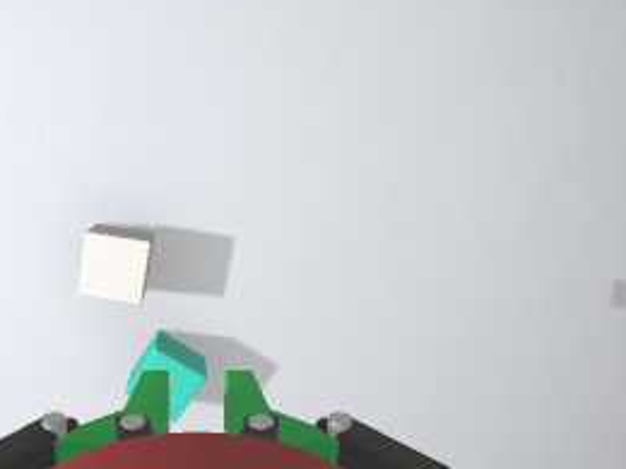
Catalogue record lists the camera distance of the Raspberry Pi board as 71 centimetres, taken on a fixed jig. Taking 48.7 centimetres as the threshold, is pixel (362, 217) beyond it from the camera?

No.

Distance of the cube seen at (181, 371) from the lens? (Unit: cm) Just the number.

26.6

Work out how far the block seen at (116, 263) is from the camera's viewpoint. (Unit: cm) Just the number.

25

